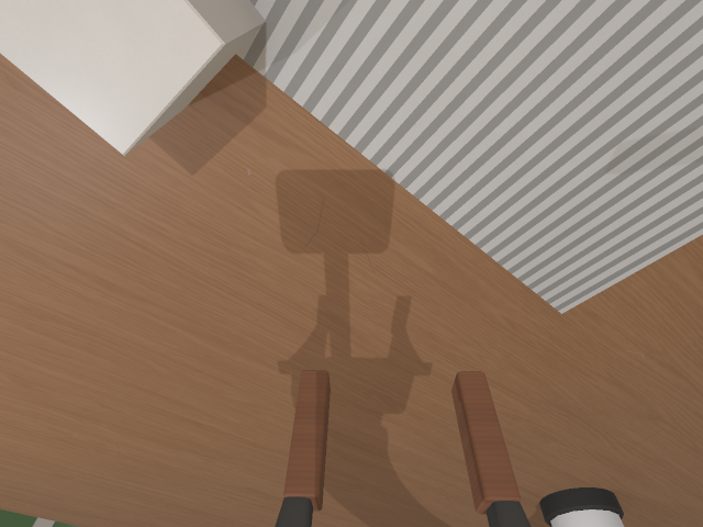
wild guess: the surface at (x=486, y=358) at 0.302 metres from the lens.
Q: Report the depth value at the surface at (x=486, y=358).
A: Around 0.289 metres.
